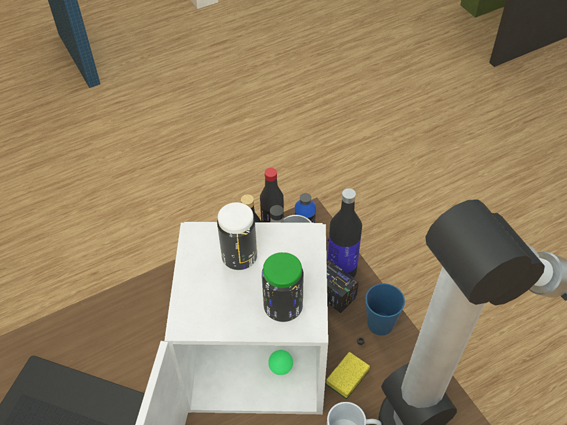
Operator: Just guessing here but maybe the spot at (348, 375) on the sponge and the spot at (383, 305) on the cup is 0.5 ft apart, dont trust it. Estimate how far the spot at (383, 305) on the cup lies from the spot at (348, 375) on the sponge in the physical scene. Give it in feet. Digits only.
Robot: 0.7
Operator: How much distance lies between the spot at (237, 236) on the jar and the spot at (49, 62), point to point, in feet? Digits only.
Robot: 8.1
